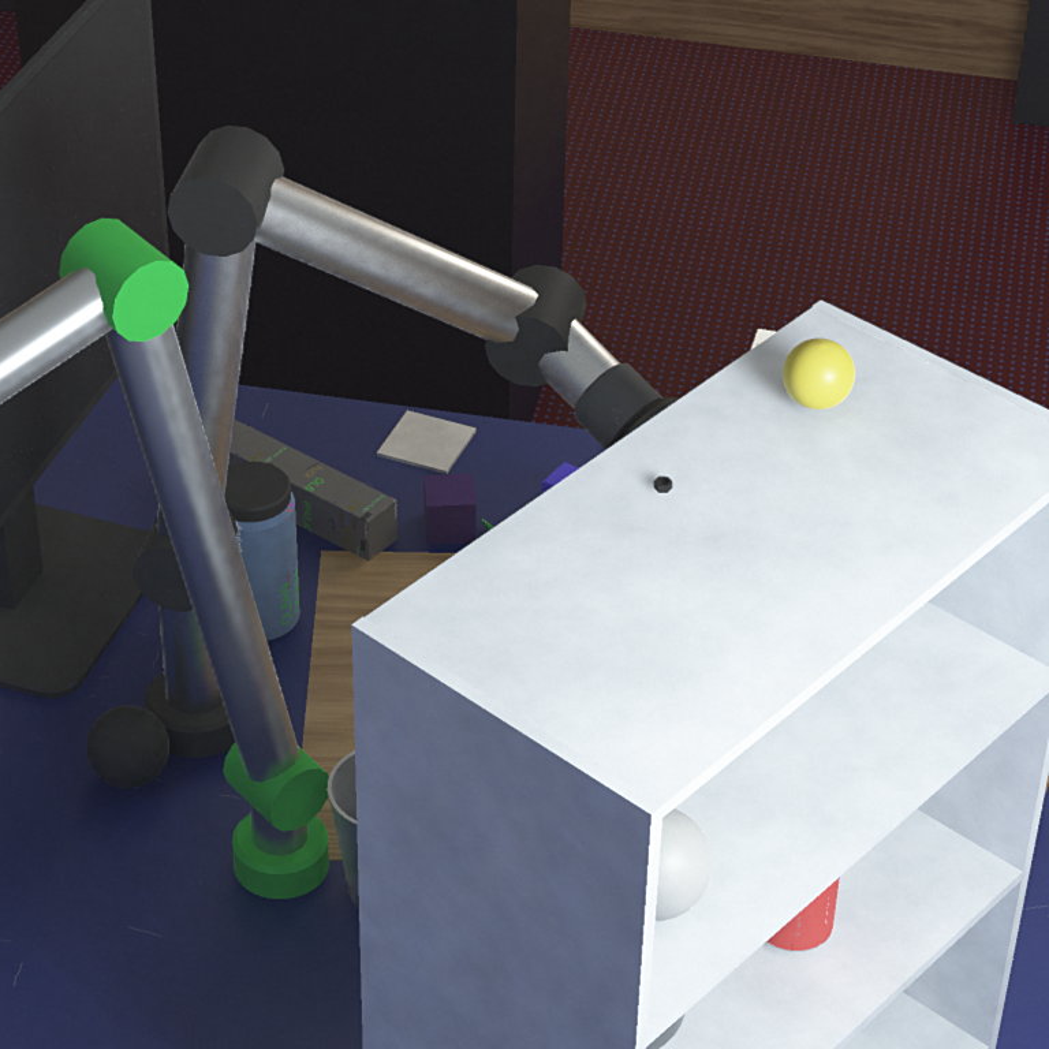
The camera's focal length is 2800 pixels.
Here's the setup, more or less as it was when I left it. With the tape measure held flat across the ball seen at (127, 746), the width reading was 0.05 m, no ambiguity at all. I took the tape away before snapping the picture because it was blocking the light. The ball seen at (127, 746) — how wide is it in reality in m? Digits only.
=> 0.05
